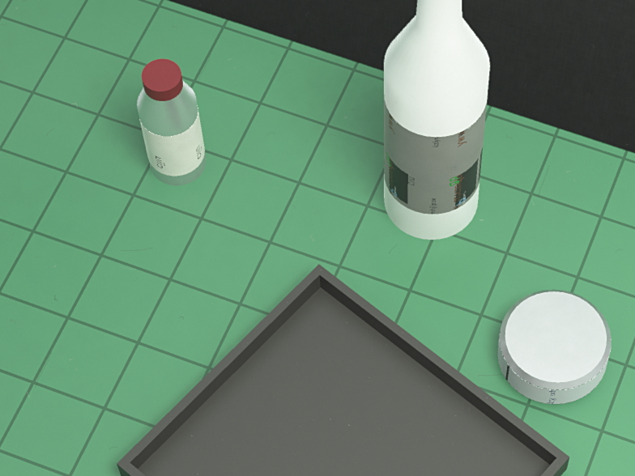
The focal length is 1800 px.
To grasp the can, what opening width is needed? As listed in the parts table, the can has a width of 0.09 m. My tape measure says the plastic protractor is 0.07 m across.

0.09 m

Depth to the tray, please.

1.44 m

